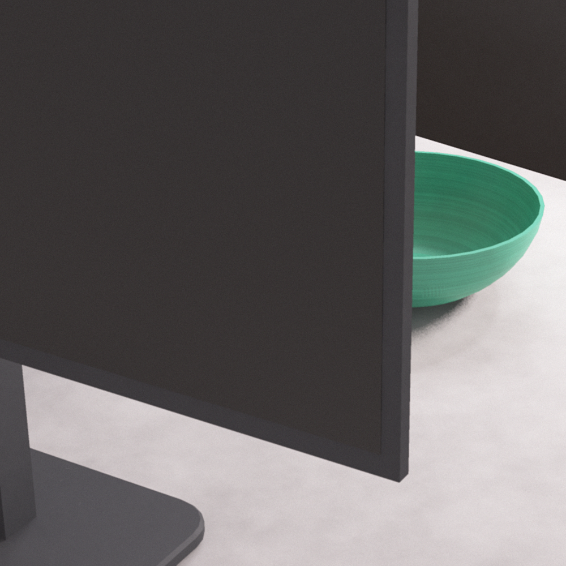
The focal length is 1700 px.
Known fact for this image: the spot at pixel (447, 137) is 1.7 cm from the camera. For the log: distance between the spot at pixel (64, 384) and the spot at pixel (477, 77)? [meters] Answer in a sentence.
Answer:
That's roughly 0.705 meters.
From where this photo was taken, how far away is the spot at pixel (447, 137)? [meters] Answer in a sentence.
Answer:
Roughly 1.673 meters. The 1.7 cm figure must have the wrong number or unit.
